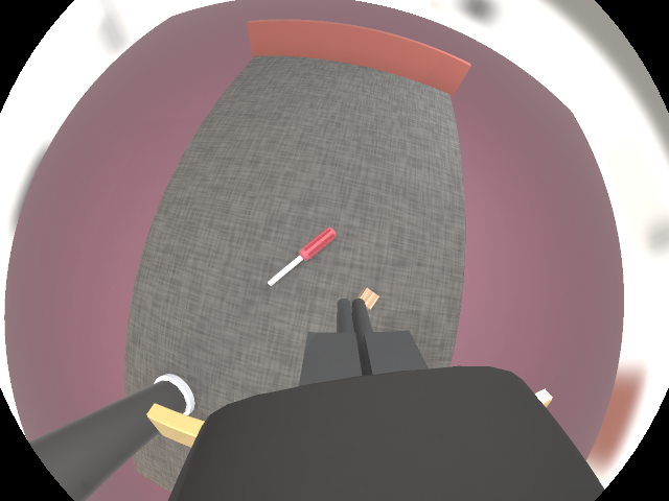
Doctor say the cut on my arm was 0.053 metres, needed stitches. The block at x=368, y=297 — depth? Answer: Approx. 0.343 metres.
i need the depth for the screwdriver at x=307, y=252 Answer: Approx. 0.356 metres.
